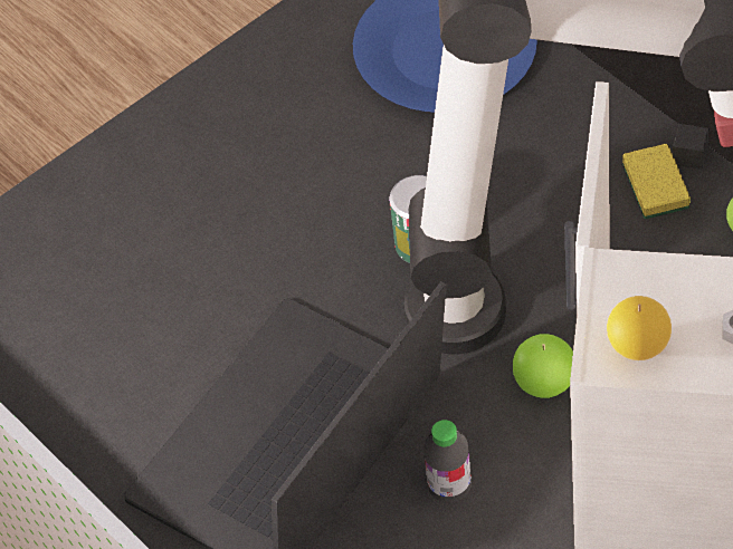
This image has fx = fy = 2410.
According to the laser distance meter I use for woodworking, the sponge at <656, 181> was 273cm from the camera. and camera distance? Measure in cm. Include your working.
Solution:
Depth = 273.0 cm, as given
So the depth is 273.0 cm.
